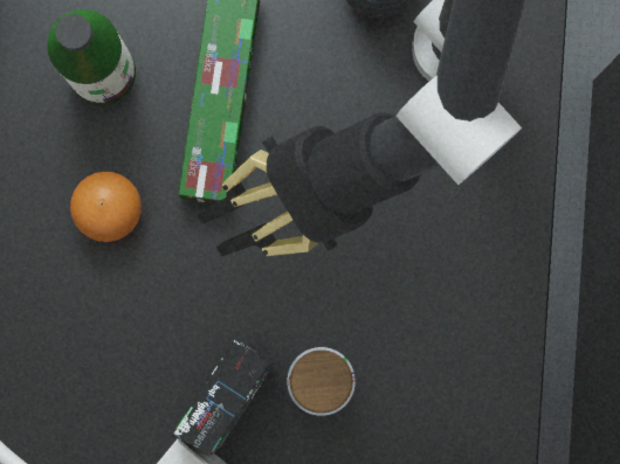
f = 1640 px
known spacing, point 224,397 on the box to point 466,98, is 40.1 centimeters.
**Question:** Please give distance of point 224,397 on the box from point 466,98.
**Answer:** 40.1 centimeters

